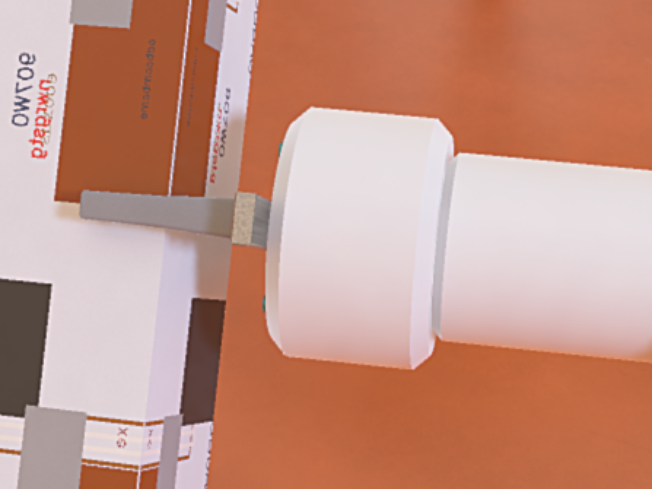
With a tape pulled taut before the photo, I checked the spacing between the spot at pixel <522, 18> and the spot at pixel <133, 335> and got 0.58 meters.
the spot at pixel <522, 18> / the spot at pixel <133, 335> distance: 0.58 meters
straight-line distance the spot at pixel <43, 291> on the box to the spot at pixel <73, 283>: 0.009 meters
